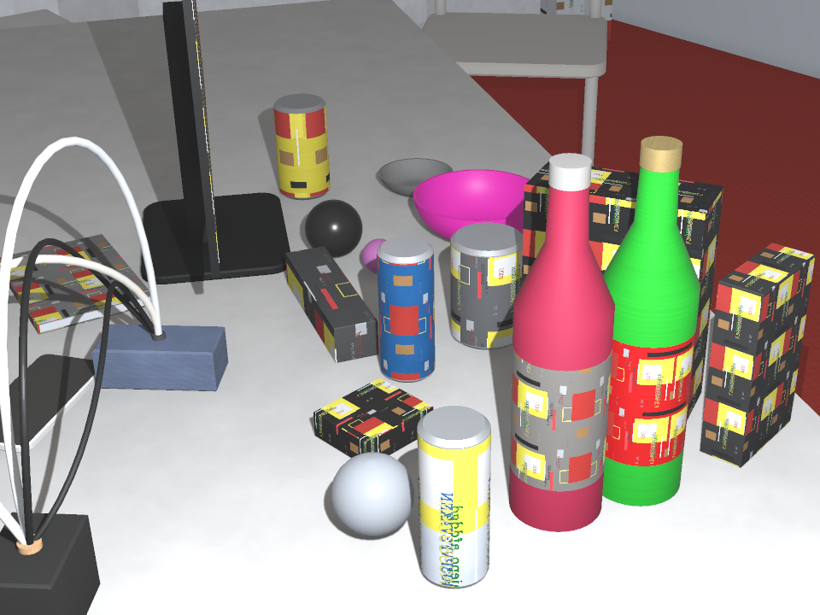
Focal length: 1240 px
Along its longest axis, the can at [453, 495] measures 0.139 metres.
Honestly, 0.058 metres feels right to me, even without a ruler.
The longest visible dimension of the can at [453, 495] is 0.139 metres.
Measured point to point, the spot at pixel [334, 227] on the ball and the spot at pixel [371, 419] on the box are 0.362 metres apart.
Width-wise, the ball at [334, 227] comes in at 0.065 metres.
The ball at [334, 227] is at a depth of 1.392 metres.
